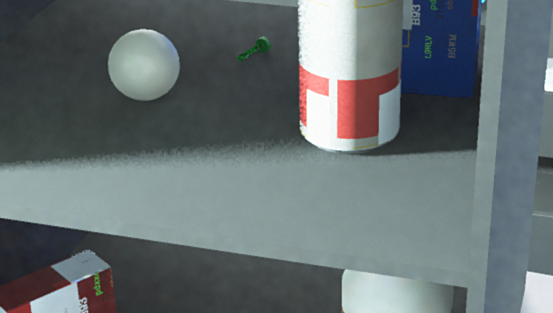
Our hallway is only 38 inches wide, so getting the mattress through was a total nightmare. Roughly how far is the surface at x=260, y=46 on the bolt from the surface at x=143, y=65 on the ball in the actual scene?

3.9 inches

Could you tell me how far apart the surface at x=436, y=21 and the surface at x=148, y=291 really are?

12.4 inches

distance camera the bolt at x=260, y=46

28.1 inches

